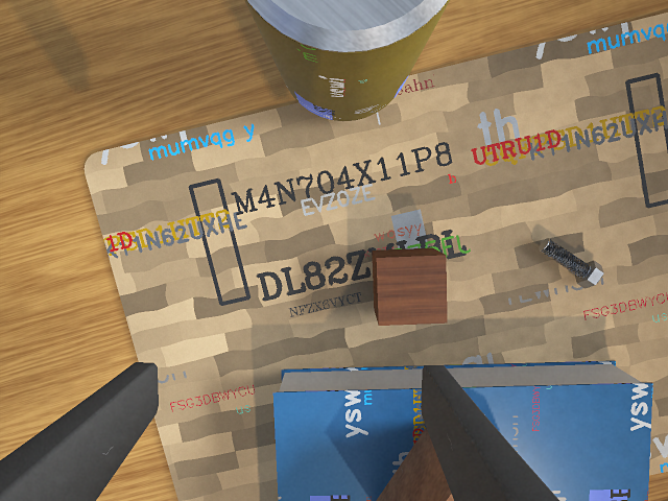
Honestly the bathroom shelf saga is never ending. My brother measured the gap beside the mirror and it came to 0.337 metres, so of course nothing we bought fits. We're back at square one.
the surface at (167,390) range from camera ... 0.26 metres
